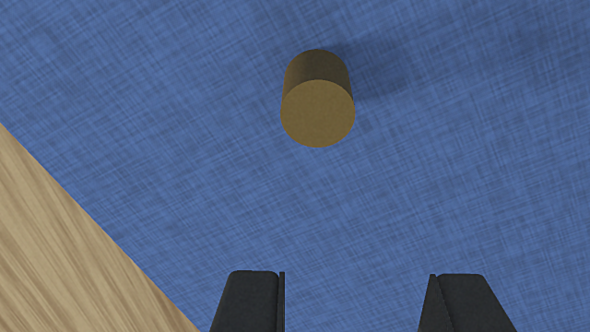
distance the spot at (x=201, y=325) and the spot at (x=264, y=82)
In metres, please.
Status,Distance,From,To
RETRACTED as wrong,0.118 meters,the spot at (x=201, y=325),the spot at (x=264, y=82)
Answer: 0.15
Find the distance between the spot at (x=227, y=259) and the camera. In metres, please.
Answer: 0.239
